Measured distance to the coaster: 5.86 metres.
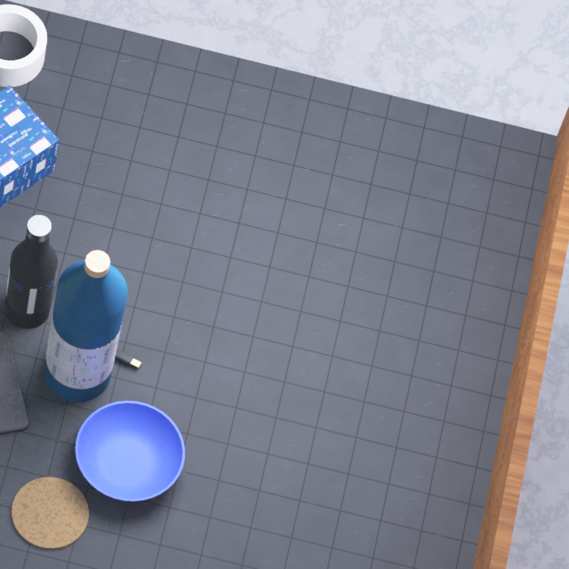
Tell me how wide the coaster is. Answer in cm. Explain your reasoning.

Depth = 586.0 cm (given)
Edges: (11, 513), (88, 513)
Size in pixels = 88 - 11 = 77 px
Focal length ≈ 3500 px
Physical size = depth · size in pixels / focal length = 586.0 · 77 / 3500 = 12.9 cm
